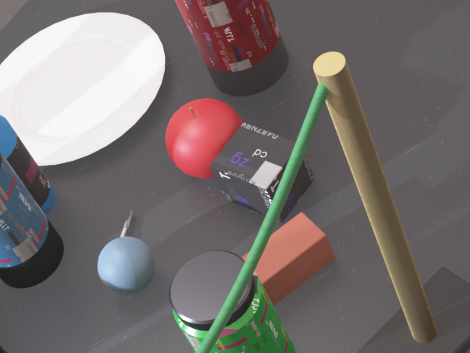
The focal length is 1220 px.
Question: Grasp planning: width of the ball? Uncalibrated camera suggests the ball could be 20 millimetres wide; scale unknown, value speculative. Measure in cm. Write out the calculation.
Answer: Distance ~ 117.3 cm
Edges: (97, 265), (155, 265)
Span in the image = 155 - 97 = 58 px
True span = distance * span in the image / focal length = 117.3 * 58 / 1220 = 5.6 cm
